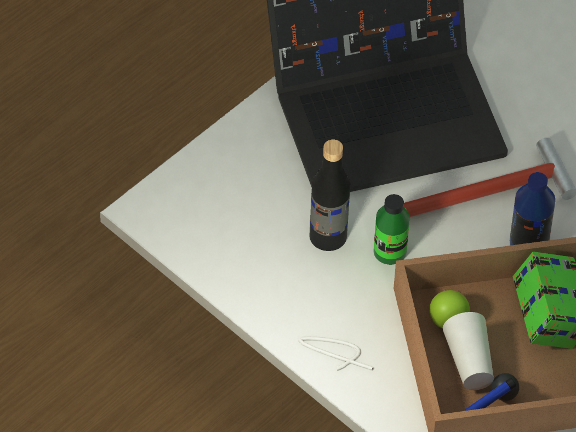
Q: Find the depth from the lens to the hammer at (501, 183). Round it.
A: 17ft.
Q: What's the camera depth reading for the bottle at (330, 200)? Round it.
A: The bottle at (330, 200) sits about 16ft away.
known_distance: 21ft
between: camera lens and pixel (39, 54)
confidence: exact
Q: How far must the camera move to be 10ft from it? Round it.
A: That comes to 11ft.
